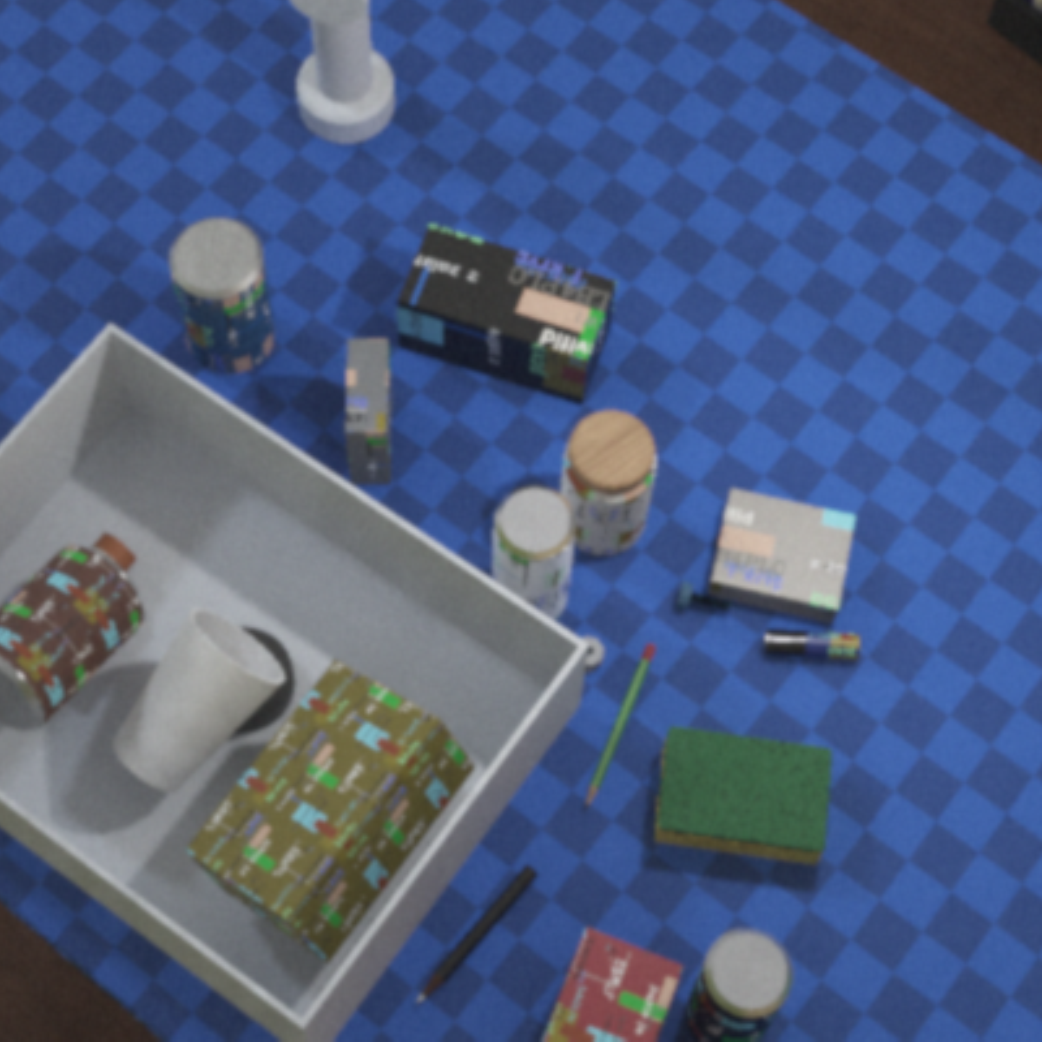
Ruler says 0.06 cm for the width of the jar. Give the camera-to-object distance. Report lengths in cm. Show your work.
0.06 cm can't be right, so I'll go by the picture.
True span ≈ 5.8 cm
Opposite edges: (564, 478), (650, 487)
Apparent span = √((650 − 564)² + (487 − 478)²) = 86 px
Focal length ≈ 2270 px
Depth = focal length × true span ÷ apparent span = 2270 × 5.8 ÷ 86 = 153.1 cm
